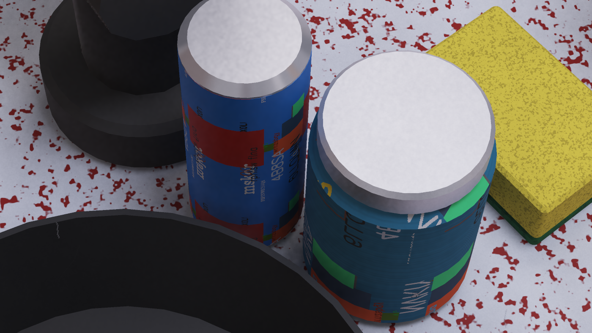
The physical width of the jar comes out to 75 mm.
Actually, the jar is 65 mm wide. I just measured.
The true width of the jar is 65 mm.
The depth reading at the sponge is 581 mm.
